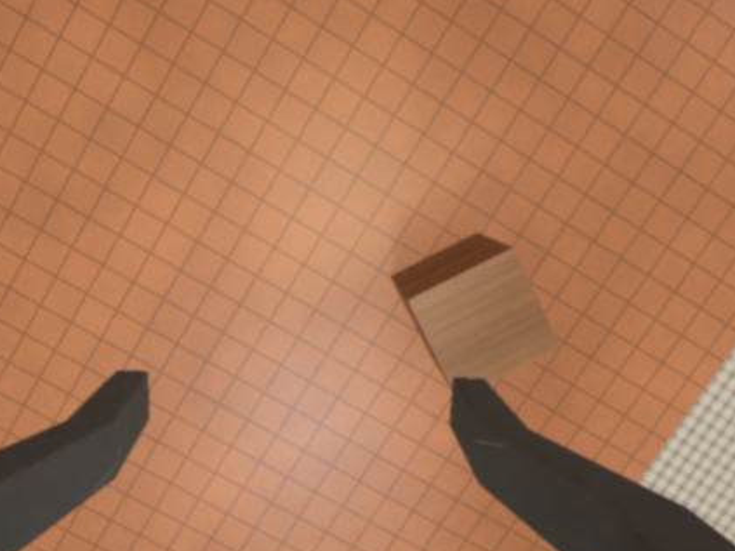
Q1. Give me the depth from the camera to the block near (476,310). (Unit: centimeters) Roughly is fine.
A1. 25

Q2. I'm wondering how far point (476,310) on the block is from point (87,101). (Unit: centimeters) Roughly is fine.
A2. 22

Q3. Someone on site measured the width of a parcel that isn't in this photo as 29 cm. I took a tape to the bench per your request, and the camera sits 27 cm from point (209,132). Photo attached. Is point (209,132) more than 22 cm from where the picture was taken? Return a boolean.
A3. True

